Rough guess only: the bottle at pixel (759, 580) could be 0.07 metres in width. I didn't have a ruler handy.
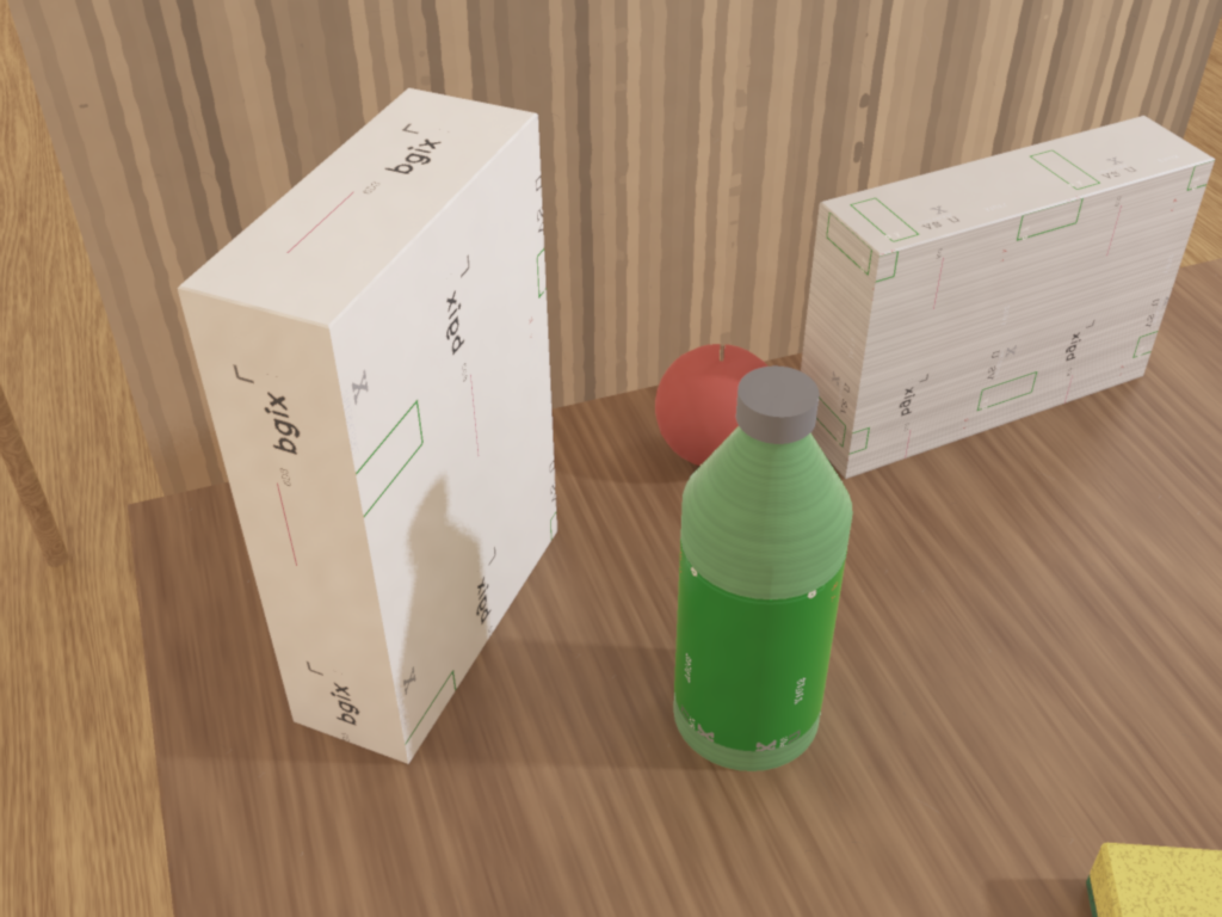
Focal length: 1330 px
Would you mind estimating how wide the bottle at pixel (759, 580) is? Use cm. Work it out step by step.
Distance ~ 53.3 cm
Endpoints: (679, 564), (842, 572)
Span in the image = sqrt((842 - 679)**2 + (572 - 564)**2) = 163 px
Real span = distance * span in the image / focal length = 53.3 * 163 / 1330 = 6.5 cm
